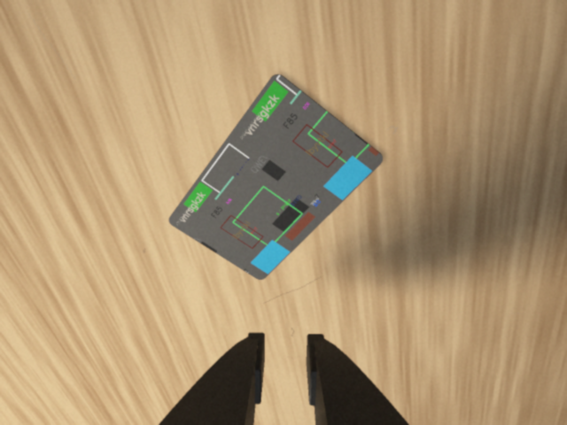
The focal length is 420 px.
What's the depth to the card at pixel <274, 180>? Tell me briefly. The depth of the card at pixel <274, 180> is 17.5cm.
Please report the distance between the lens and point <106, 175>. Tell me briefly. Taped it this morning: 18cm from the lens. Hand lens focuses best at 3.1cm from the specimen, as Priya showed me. The distance between the lens and point <106, 175> is 18cm.
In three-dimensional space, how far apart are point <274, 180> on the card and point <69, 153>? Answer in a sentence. The distance from point <274, 180> on the card to point <69, 153> is 8.7cm.
